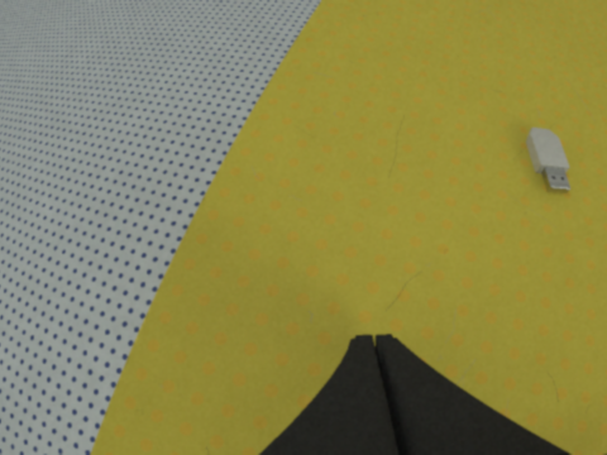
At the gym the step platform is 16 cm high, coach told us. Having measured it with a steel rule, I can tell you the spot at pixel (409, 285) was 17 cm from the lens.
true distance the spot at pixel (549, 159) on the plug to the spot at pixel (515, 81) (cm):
8
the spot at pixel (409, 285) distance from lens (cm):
17
